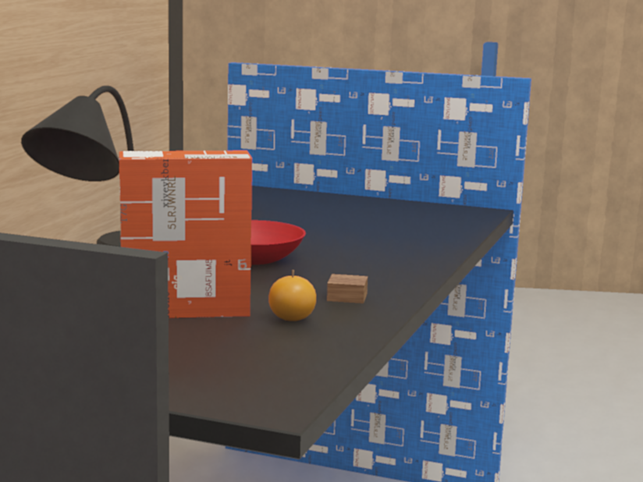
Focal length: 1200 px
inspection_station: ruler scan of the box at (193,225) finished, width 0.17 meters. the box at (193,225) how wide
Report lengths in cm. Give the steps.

Actual size ≈ 17.0 cm (from the question)
There's nothing to calculate: the width is 17.0 cm.
